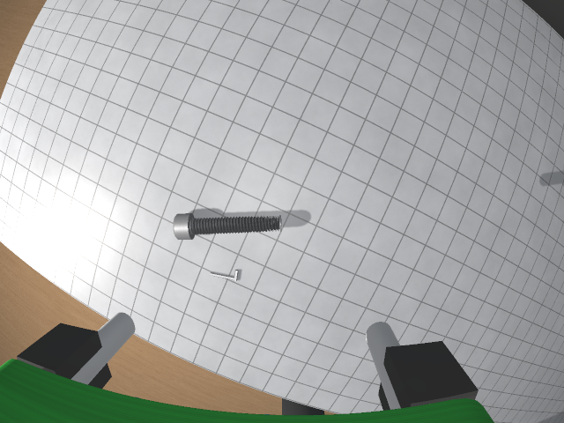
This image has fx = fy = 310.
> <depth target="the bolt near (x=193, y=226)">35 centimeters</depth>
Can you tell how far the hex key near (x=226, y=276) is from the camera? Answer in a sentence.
The depth of the hex key near (x=226, y=276) is 38 centimeters.
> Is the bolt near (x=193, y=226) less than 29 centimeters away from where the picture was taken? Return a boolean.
false
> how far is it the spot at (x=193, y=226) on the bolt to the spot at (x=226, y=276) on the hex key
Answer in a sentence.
Between the spot at (x=193, y=226) on the bolt and the spot at (x=226, y=276) on the hex key, the distance is 8 centimeters.
